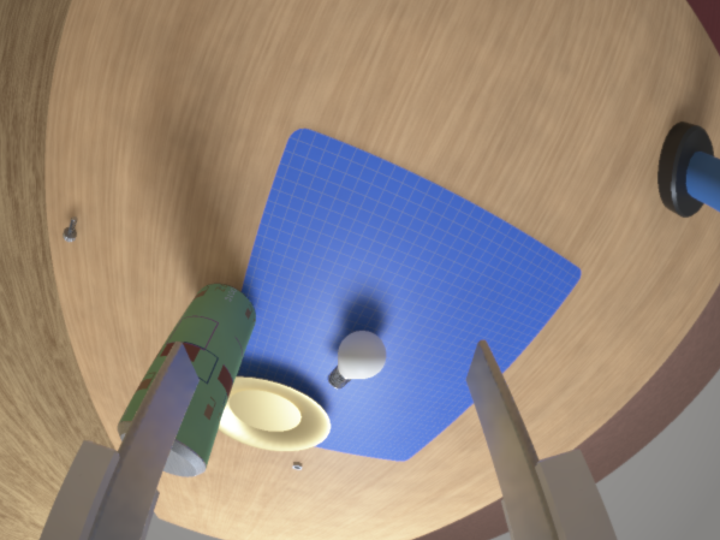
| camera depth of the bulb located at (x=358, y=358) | 21.5 cm. |
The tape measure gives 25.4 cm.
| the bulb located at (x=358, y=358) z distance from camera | 25.4 cm. |
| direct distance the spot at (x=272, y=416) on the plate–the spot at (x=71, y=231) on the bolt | 32.2 cm. |
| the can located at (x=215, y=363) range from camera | 19 cm. |
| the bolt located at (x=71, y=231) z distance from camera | 21.6 cm. |
